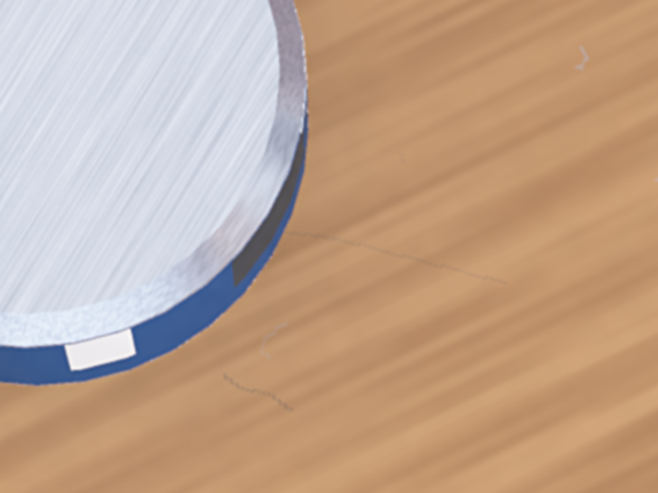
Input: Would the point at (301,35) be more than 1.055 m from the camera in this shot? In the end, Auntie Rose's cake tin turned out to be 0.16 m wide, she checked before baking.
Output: No
